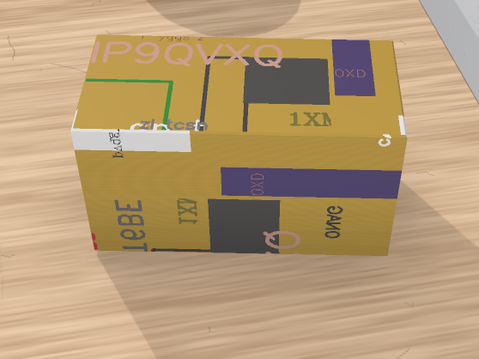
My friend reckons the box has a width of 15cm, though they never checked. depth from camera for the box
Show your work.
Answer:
True span ≈ 12.7 cm
Opposite edges: (73, 142), (405, 148)
Span in the image = √((405 − 73)² + (148 − 142)²) = 332 px
Focal length ≈ 860 px
Distance = focal length × true span ÷ span in the image = 860 × 12.7 ÷ 332 = 32.9 cm
